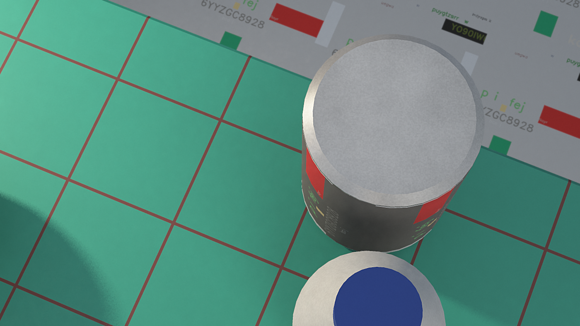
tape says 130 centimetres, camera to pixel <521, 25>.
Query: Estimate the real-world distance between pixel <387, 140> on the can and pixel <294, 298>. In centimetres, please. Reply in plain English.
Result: 11 centimetres
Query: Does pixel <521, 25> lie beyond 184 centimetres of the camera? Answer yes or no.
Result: No.
